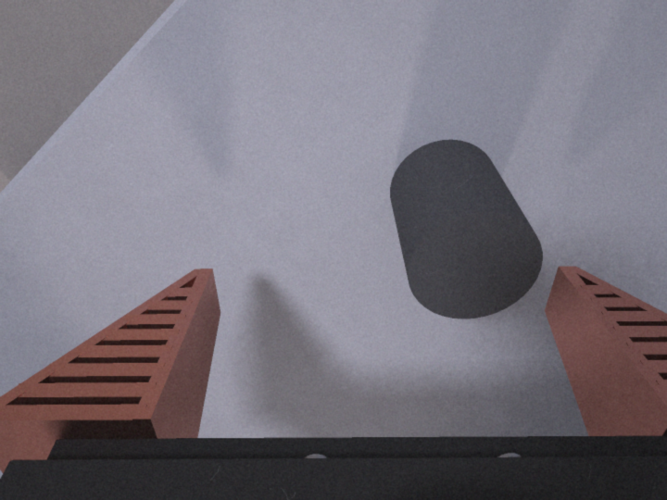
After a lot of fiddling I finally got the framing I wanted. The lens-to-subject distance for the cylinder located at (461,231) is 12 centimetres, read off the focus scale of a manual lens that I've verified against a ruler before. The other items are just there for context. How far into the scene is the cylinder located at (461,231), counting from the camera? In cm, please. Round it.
12 centimetres
